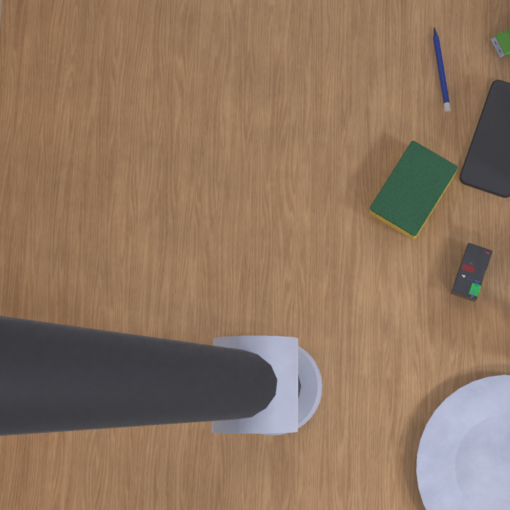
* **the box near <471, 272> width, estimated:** 3 centimetres
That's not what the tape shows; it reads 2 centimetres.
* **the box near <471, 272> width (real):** 2 centimetres
